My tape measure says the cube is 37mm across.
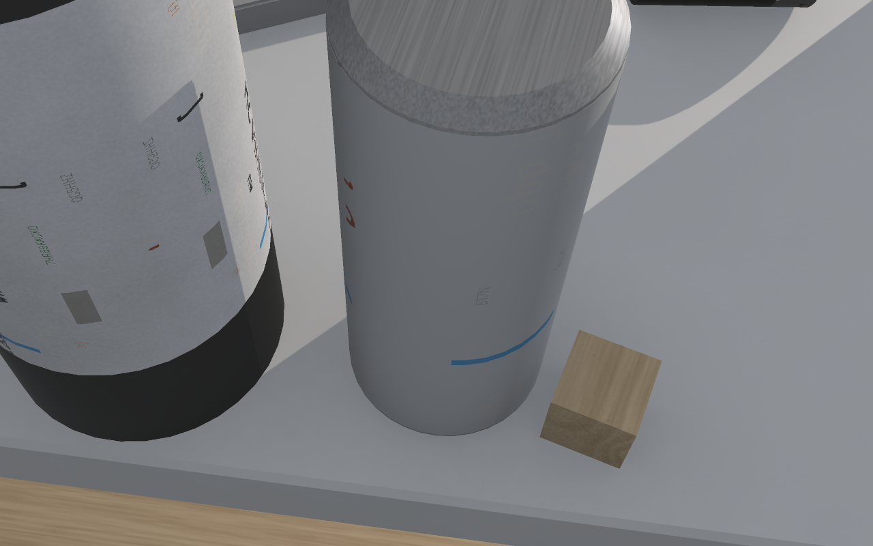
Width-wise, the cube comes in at 37mm.
